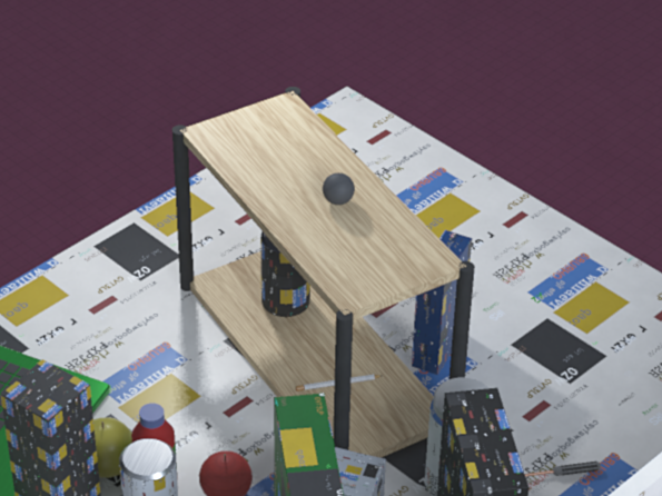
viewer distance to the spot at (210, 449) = 7.8 ft
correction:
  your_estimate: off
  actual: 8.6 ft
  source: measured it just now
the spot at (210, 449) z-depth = 8.6 ft
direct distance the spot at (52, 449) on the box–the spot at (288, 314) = 1.8 ft
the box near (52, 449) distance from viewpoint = 7.8 ft
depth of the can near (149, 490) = 7.9 ft
